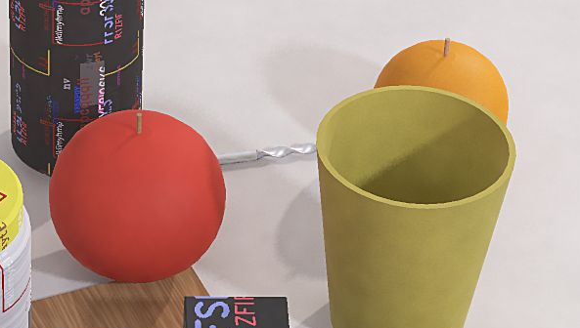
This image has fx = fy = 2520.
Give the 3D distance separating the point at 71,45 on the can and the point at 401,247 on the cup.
About 20.3 cm.
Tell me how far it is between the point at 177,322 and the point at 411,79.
About 17.6 cm.
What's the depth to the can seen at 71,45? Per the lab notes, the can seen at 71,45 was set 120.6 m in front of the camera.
120.6 m can't be right. It looks like about 120.6 cm.
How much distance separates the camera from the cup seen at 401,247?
About 111.3 cm.
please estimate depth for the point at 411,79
About 124.8 cm.
